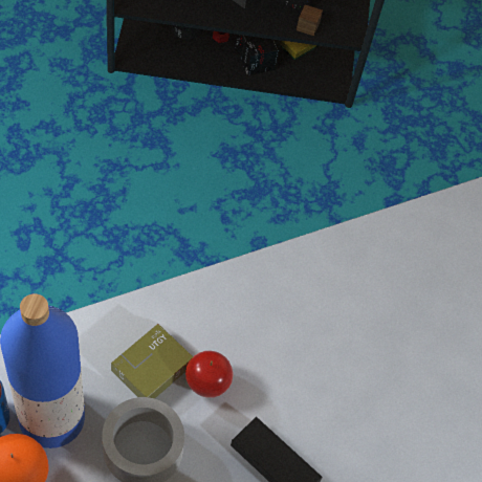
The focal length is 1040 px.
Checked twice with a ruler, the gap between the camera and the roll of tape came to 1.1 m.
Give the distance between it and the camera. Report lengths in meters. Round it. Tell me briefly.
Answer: It's 1.1 m, as stated.
